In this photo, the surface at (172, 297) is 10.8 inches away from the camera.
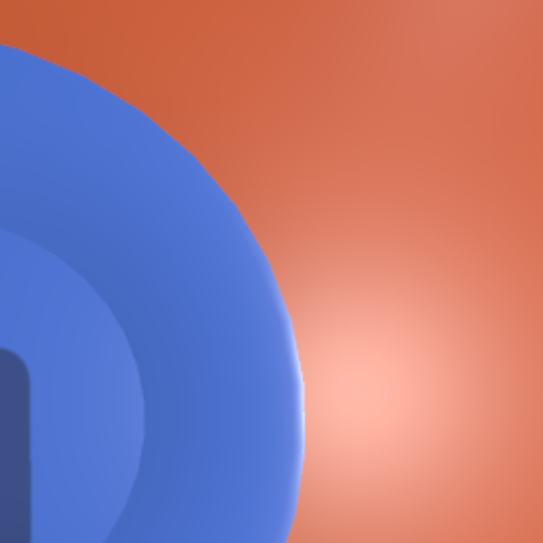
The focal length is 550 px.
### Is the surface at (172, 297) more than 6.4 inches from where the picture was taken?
Yes

